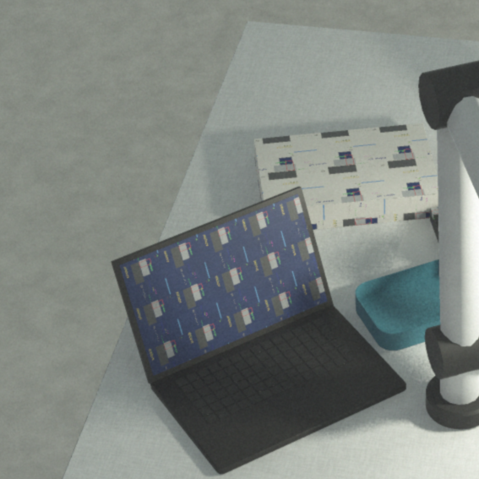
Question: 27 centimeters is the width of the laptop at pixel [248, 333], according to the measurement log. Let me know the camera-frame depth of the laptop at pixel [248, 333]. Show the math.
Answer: Actual span ≈ 27.0 cm (as stated)
Edge pixels: (146, 377), (329, 293)
Span in pixels = √((329 - 146)² + (377 - 293)²) = 201 px
Focal length ≈ 1940 px
Depth = focal length × actual span / span in pixels = 1940 × 27.0 / 201 = 260.6 cm
